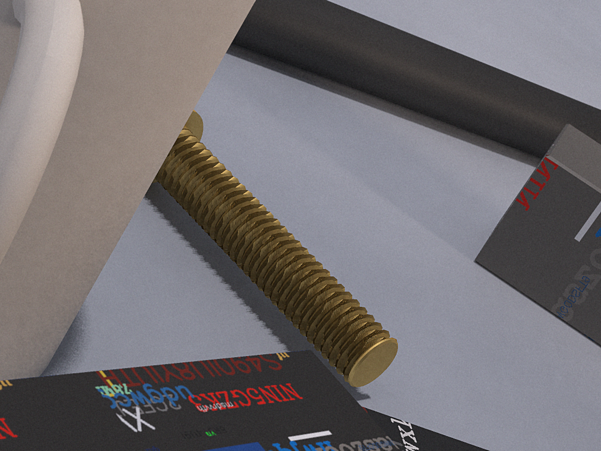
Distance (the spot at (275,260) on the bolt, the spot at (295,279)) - 0.7 centimetres
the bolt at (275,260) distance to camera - 41.4 centimetres
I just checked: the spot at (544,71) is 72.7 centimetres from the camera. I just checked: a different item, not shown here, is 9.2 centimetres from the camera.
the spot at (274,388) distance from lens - 26.4 centimetres
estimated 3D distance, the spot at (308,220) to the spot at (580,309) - 9.3 centimetres
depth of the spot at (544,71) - 72.7 centimetres
